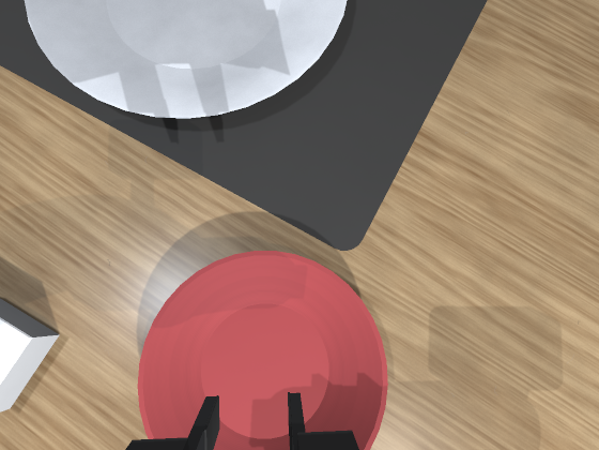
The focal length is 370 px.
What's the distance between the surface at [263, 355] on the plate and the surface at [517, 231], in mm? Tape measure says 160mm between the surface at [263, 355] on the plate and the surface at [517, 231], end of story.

160mm

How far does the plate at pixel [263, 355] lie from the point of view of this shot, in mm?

193mm

